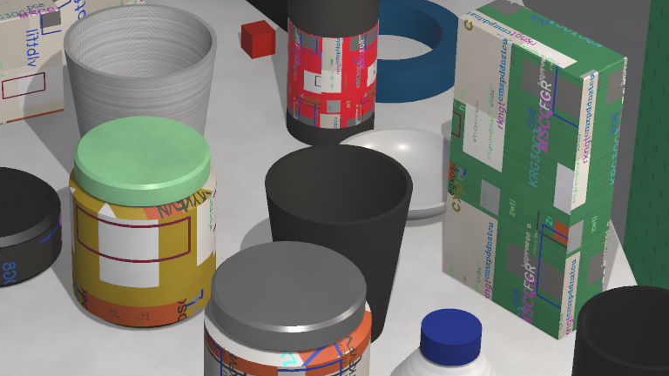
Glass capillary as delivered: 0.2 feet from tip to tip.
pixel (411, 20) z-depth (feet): 5.5
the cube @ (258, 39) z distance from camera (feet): 5.4
